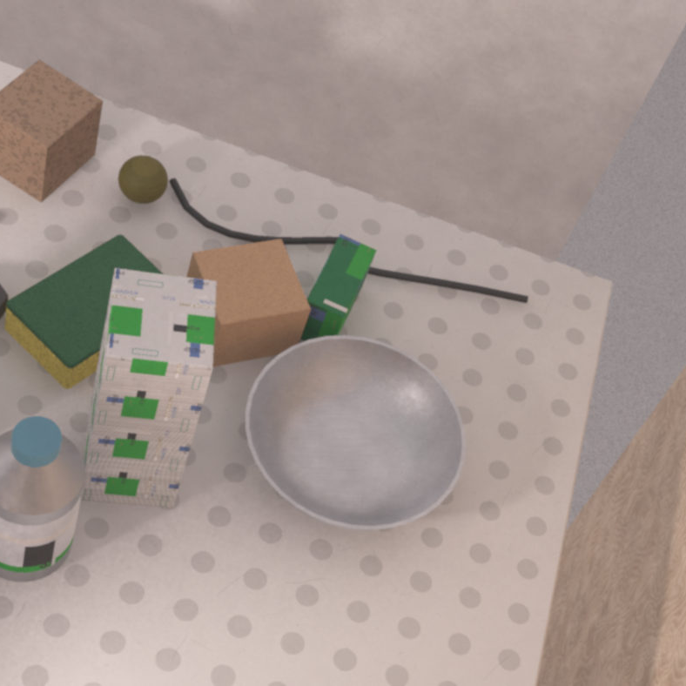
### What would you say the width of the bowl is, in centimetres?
16.7 centimeters

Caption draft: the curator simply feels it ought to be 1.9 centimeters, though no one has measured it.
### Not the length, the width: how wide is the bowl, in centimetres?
16.7 centimeters

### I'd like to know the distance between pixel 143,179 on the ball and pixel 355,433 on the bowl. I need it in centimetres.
27 centimeters

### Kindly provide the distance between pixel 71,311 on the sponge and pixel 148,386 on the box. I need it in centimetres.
19.4 centimeters

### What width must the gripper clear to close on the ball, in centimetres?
3.8 centimeters

